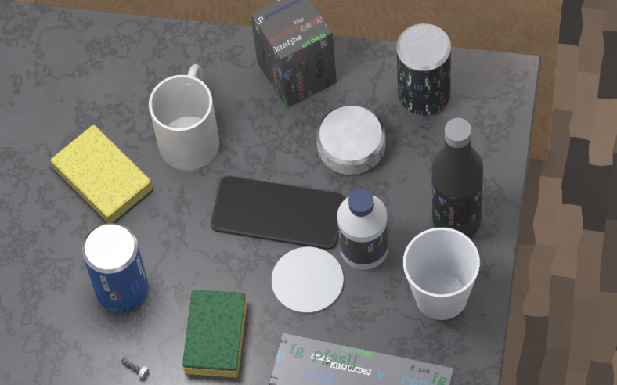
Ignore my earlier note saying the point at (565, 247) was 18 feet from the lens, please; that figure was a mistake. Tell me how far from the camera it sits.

about 12.6 feet

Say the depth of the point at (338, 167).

about 9.5 feet

